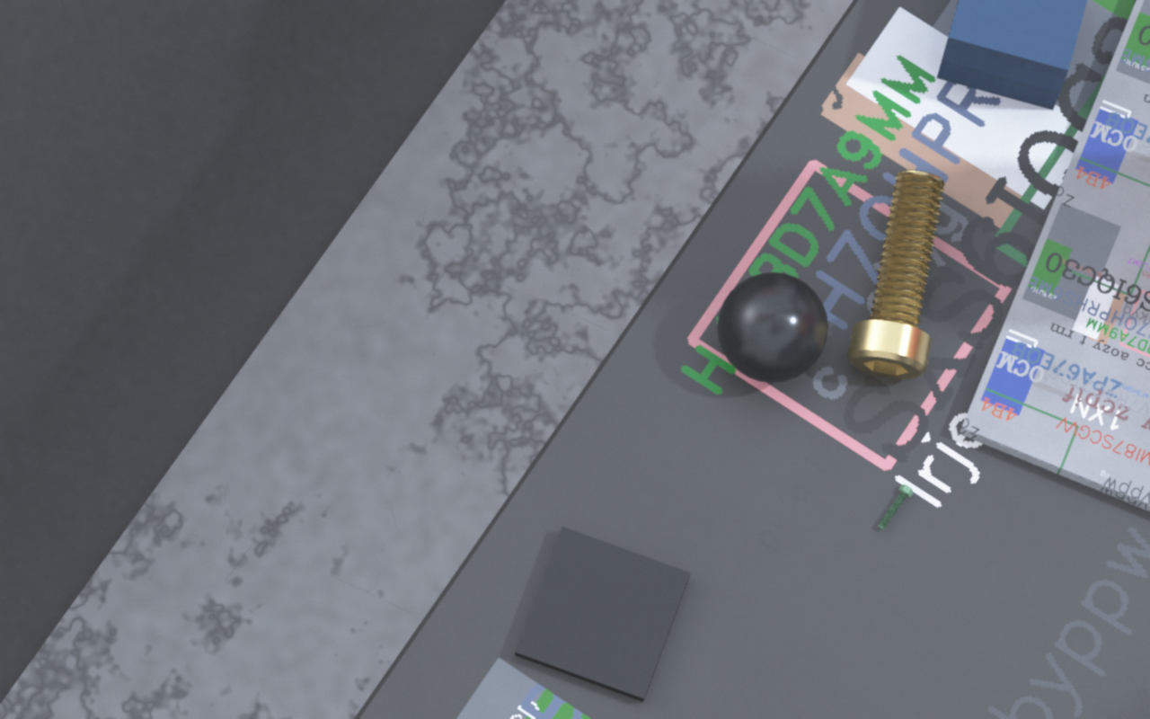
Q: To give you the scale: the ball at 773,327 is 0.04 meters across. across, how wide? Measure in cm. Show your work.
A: Physical size ≈ 4.0 cm (as stated)
Answer: 4.0 cm
